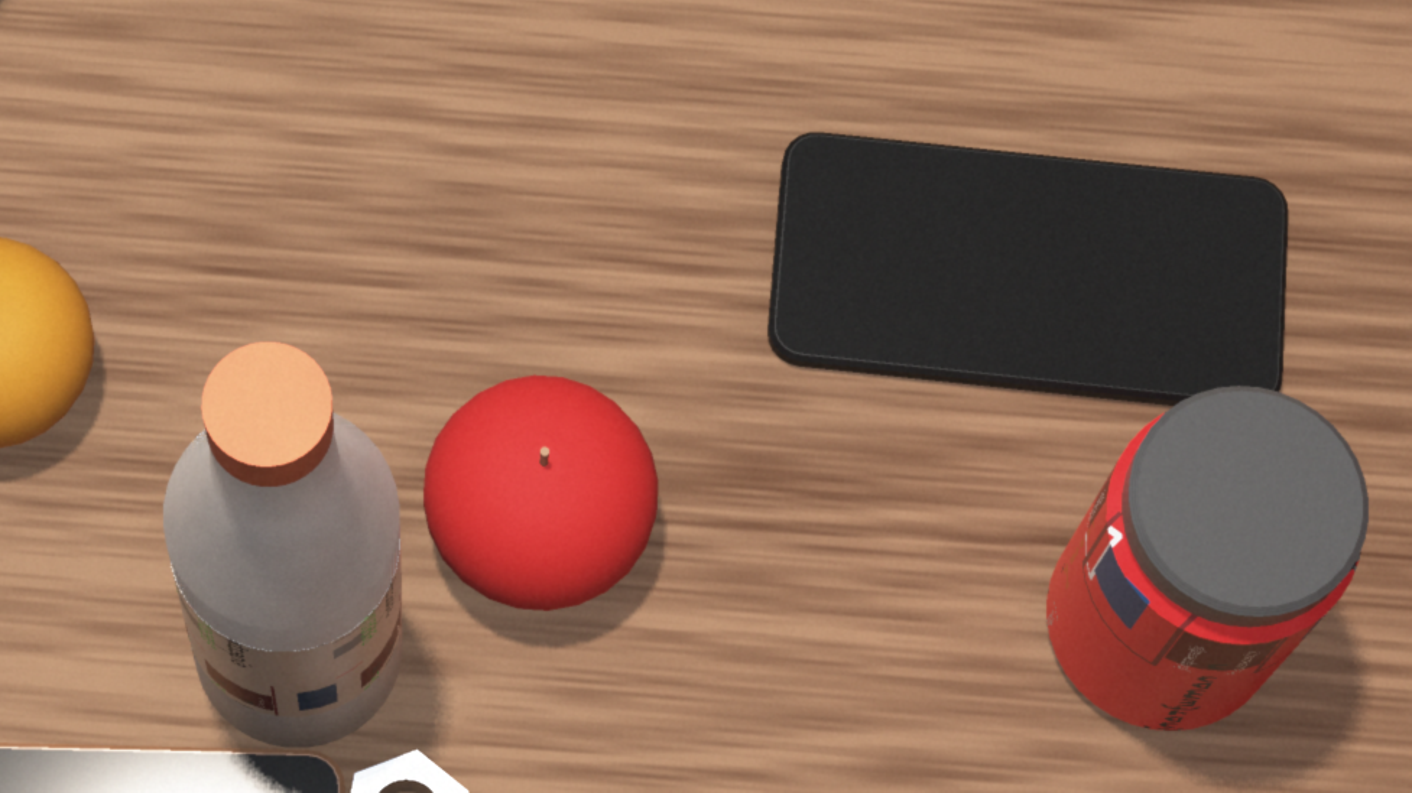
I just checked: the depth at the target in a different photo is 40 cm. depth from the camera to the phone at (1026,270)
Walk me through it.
Physical span ≈ 15.0 cm
Edges: (775, 246), (1284, 298)
Span in the image = √((1284 - 775)² + (298 - 246)²) = 512 px
Focal length ≈ 3790 px
Distance from the camera = focal length · physical span / span in the image = 3790 · 15.0 / 512 = 111.0 cm
